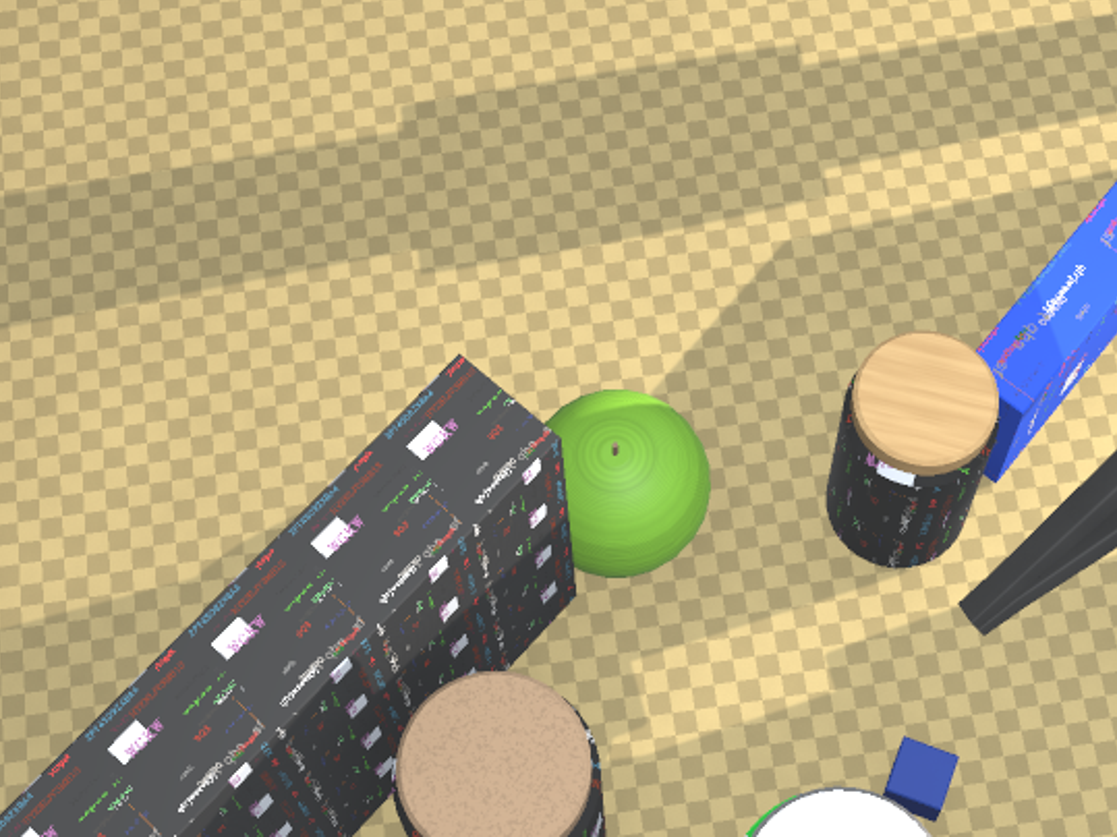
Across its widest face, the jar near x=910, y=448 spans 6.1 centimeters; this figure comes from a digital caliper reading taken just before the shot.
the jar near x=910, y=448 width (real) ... 6.1 centimeters.
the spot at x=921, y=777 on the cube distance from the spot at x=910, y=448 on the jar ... 15.4 centimeters.
